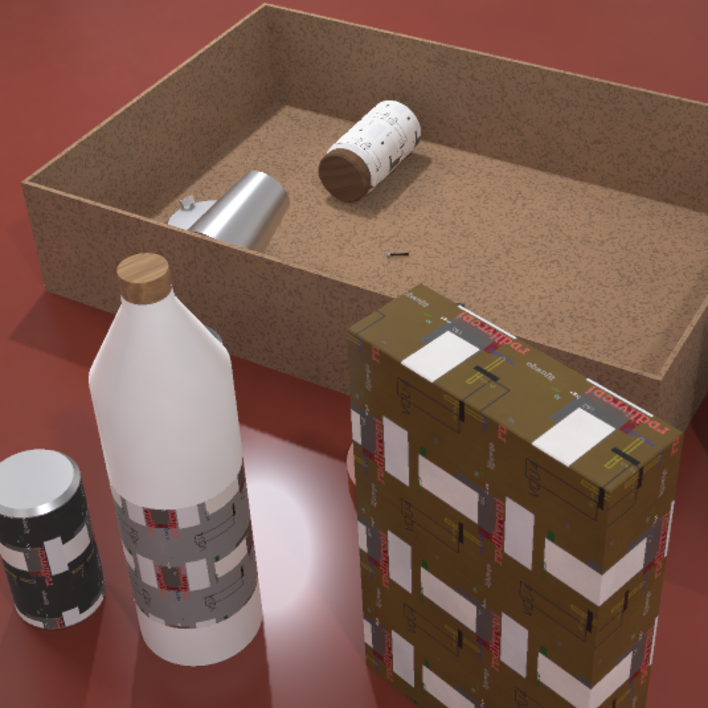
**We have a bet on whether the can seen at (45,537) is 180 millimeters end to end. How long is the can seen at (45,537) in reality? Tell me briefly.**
Roughly 132 millimeters.

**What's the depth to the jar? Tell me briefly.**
Depth: 1415 millimeters.

